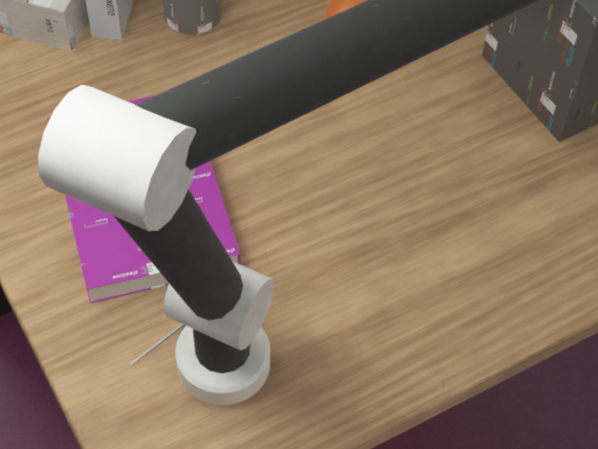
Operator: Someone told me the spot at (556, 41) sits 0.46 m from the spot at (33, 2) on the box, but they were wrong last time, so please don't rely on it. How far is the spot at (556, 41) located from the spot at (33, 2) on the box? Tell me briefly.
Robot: Close to 0.63 m.
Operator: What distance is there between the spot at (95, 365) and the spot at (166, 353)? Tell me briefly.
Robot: Roughly 0.08 m.
